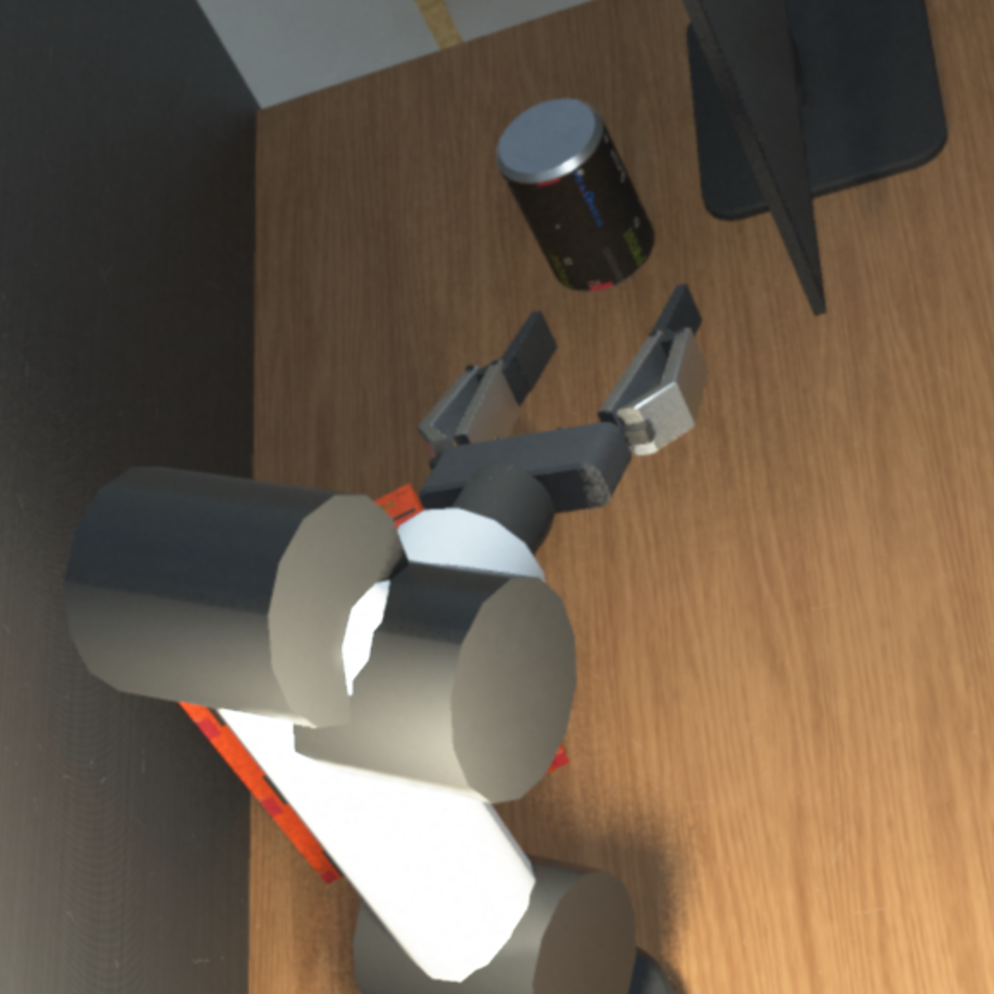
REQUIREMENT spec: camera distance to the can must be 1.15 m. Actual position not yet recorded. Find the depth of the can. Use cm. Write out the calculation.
Actual span ≈ 7.2 cm
Opposite edges: (525, 221), (625, 171)
Span in the image = √((625 − 525)² + (221 − 171)²) = 112 px
Focal length ≈ 2810 px
Depth = focal length × actual span ÷ span in the image = 2810 × 7.2 ÷ 112 = 180.6 cm
